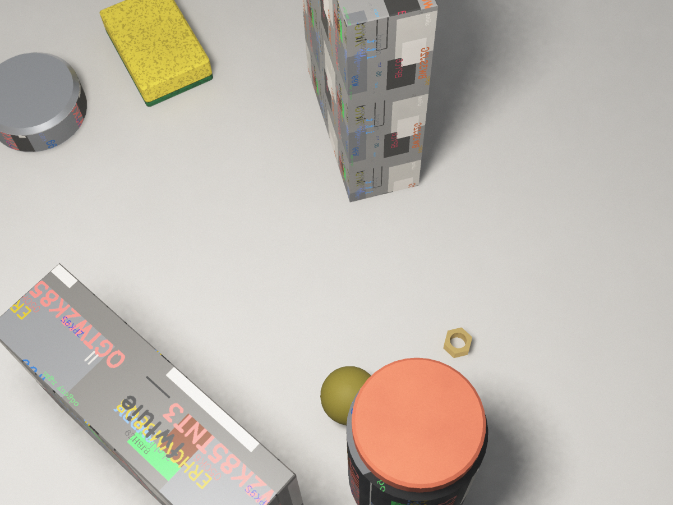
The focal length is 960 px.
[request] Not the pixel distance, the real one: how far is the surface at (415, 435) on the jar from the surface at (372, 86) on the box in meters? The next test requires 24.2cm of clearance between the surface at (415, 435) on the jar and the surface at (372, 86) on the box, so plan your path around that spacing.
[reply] About 0.24m.
